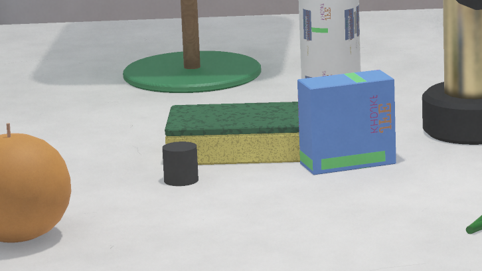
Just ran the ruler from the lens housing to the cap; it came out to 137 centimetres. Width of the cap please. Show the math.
Distance from the camera ≈ 137.0 cm (from the question)
Opposite edges: (163, 164), (197, 162)
Apparent size = √((197 - 163)² + (164 - 162)²) = 34 px
Focal length ≈ 2080 px
Real size = distance from the camera · apparent size / focal length = 137.0 · 34 / 2080 = 2.2 cm
